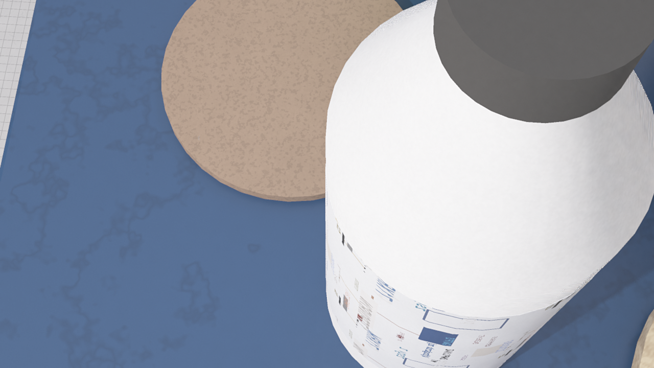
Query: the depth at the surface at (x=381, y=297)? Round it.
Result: Approximately 18 centimeters.
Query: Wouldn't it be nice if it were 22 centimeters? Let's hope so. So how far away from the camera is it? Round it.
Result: The surface at (x=381, y=297) sits about 18 centimeters away.
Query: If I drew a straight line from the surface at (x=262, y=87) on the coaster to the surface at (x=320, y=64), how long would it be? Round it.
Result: About 2 centimeters.
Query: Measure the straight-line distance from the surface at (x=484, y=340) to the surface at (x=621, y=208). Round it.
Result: Approximately 5 centimeters.
